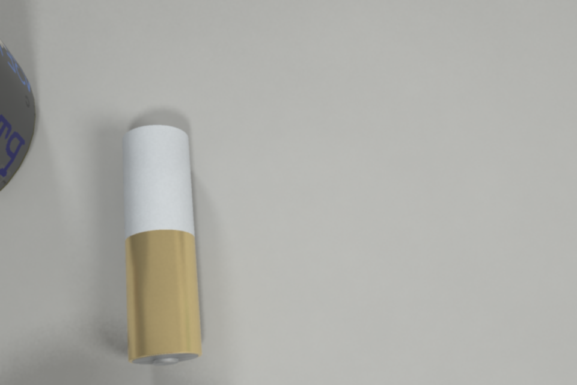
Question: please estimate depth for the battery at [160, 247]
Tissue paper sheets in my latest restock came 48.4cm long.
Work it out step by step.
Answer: Physical span ~ 7.2 cm
Edges: (158, 125), (165, 365)
Span in the image = sqrt((165 - 158)**2 + (365 - 125)**2) = 240 px
Focal length ~ 670 px
Distance = focal length * physical span / span in the image = 670 * 7.2 / 240 = 20.1 cm
